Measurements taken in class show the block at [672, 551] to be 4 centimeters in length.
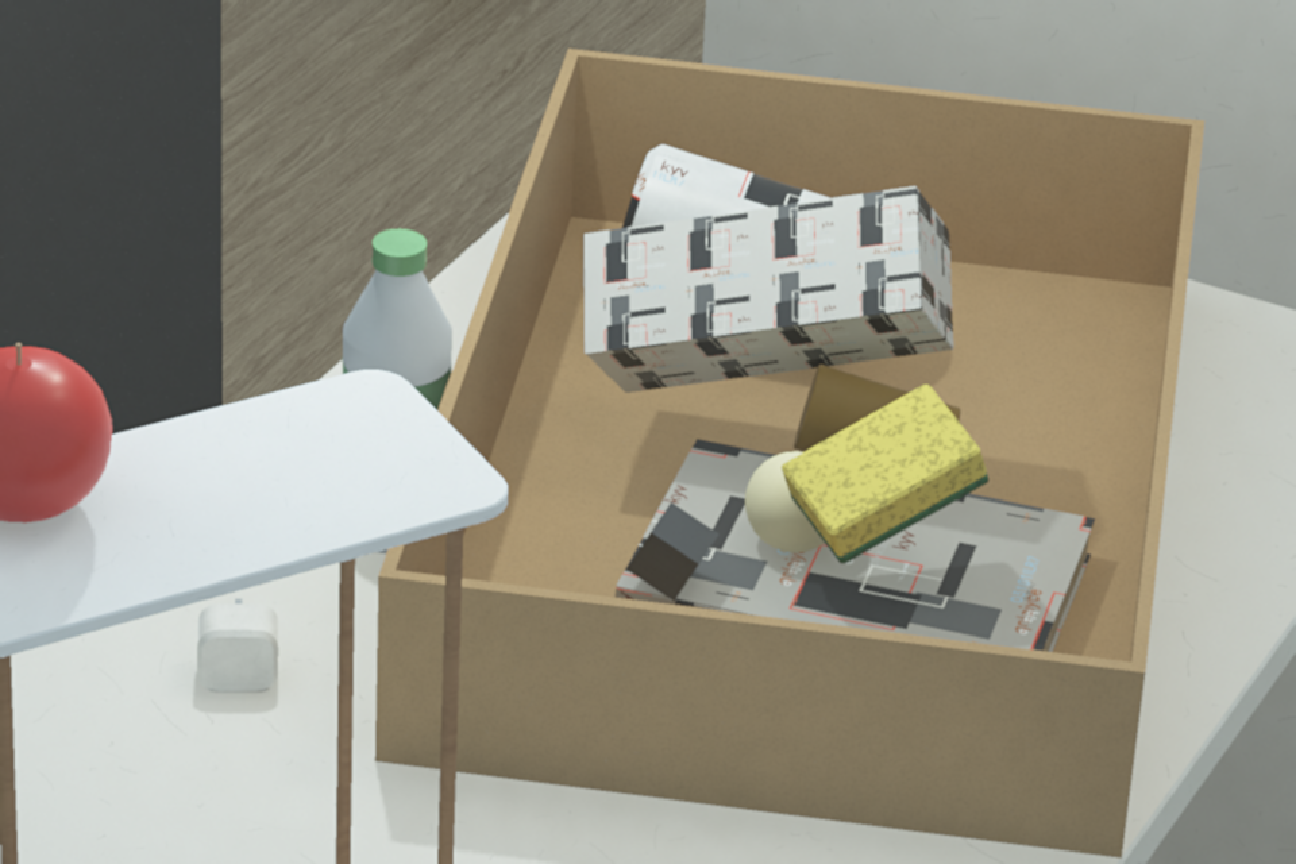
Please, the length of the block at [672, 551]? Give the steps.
Actual span = 4.0 cm (from the question)
So the length is 4.0 cm.
